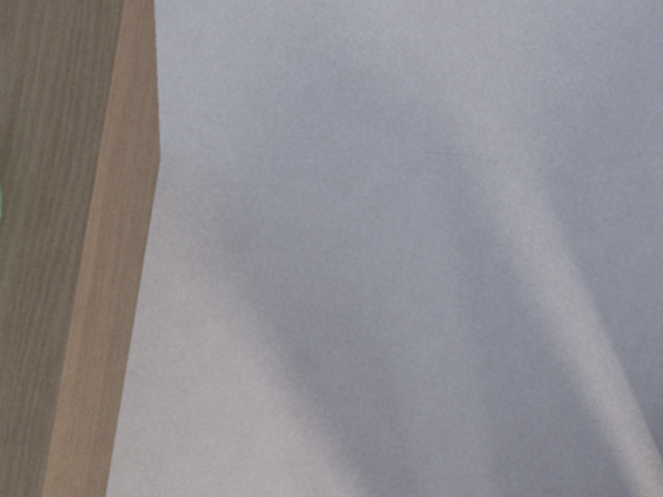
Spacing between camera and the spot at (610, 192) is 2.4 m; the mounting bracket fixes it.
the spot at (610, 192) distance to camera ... 2.4 m.
